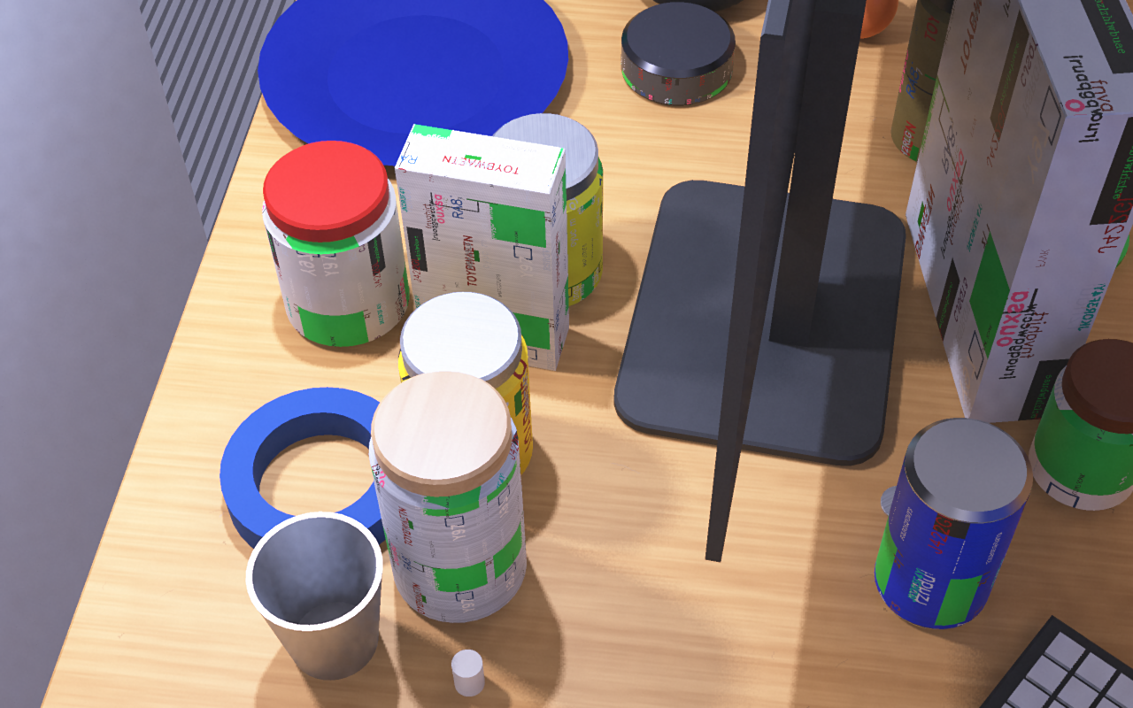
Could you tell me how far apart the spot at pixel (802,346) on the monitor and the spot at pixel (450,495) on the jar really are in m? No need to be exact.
My estimate is 0.31m.
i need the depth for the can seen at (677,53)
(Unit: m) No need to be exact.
1.14m, roughly.
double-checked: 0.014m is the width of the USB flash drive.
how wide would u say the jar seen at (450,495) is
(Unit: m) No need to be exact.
About 0.08m across.
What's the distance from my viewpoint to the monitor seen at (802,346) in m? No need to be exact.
1m from the camera.
